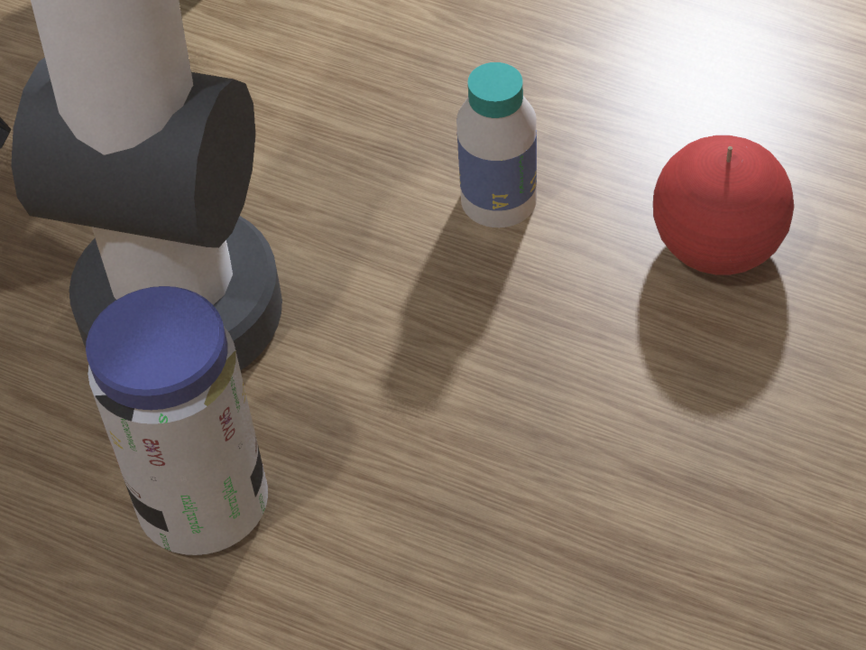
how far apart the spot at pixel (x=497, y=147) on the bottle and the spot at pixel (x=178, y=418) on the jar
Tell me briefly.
Estimated: 10.4 in.
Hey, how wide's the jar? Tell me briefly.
2.5 in, roughly.
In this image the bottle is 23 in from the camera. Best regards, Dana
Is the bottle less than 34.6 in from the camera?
Yes.
